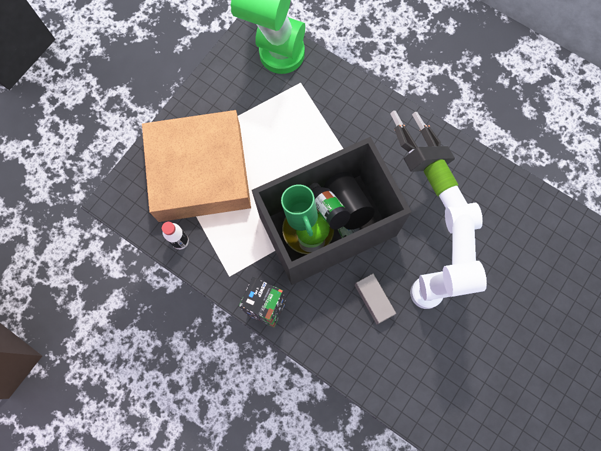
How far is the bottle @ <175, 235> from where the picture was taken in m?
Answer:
1.38 meters
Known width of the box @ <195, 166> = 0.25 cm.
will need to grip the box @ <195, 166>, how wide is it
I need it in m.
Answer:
It looks closer to 0.25 meters, so I'd double-check that 0.25 cm.
